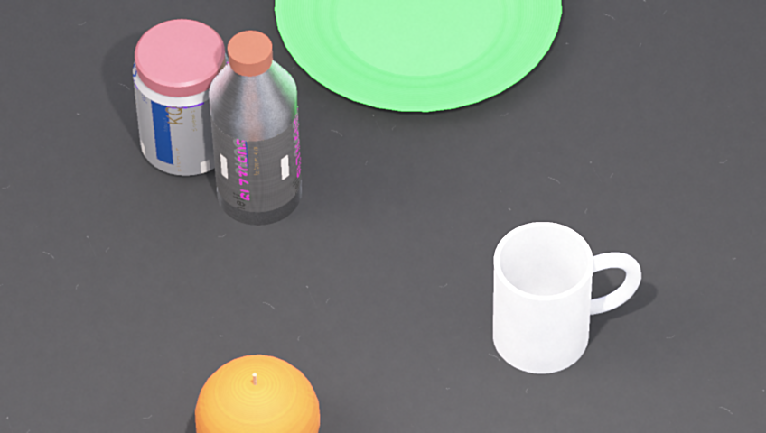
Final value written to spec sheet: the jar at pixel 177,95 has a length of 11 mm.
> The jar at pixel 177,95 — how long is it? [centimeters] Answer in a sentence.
11 mm can't be right. It looks like about 11 centimetres.
